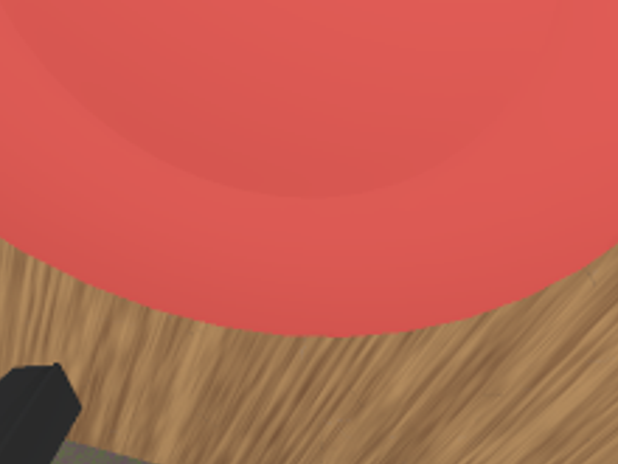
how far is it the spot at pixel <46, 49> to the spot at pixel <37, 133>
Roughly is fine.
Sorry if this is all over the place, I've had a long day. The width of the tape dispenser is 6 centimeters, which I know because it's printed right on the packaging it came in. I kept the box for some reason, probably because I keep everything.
~3 centimeters
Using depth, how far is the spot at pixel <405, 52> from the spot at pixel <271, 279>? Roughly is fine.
~9 centimeters
